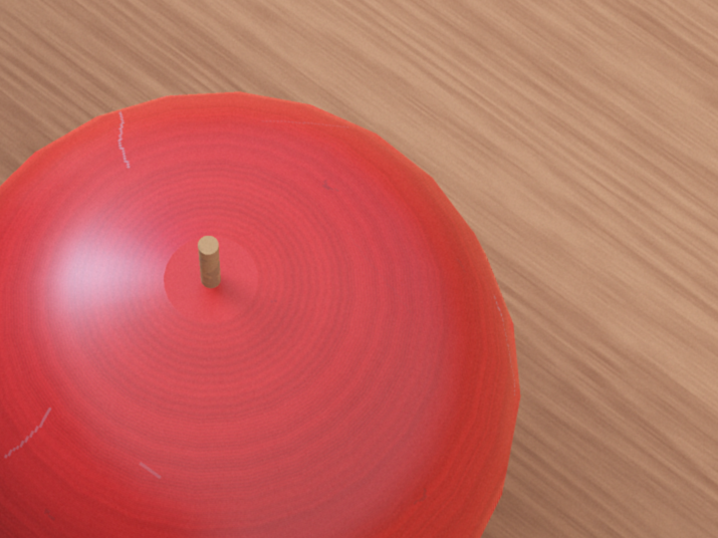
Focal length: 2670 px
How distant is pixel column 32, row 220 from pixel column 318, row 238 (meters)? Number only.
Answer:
0.037
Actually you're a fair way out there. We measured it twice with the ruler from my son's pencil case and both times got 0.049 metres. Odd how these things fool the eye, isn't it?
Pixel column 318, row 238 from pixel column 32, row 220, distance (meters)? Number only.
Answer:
0.049
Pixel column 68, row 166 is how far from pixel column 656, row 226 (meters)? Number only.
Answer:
0.145
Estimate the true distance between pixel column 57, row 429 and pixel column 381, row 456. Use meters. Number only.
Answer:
0.053
